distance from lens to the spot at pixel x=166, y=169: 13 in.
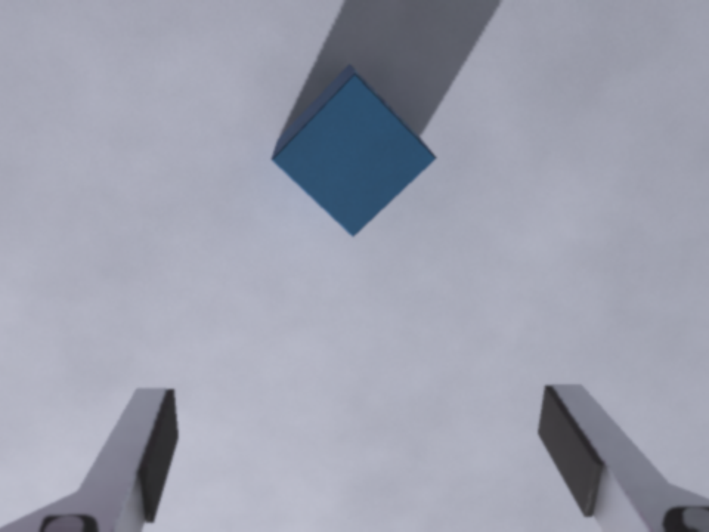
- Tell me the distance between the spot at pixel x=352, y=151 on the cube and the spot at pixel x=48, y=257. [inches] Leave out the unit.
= 7.3
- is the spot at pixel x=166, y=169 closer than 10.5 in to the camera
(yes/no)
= No
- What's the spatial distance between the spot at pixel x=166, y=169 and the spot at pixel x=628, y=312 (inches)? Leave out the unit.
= 10.6
